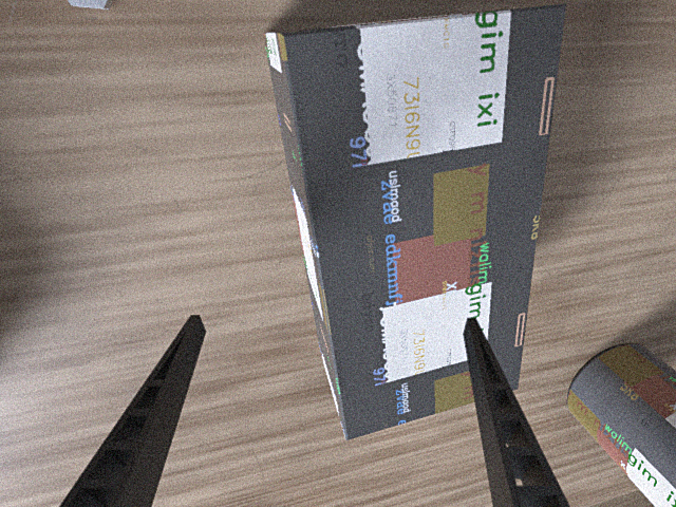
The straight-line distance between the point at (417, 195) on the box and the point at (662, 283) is 9.8 inches.
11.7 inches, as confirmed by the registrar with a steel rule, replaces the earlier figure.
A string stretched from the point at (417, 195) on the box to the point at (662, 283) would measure 11.7 inches.
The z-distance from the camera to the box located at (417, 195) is 6.4 inches.
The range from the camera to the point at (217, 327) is 10.2 inches.
